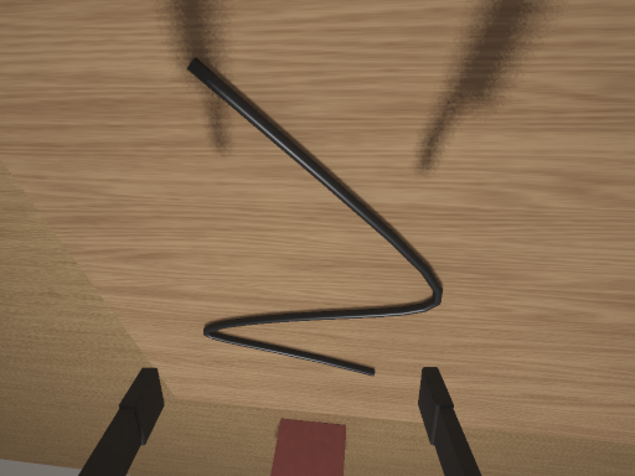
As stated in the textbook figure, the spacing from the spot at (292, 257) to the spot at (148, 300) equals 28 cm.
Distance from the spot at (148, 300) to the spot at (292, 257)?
The Euclidean distance from the spot at (292, 257) to the spot at (148, 300) measures 28 cm.
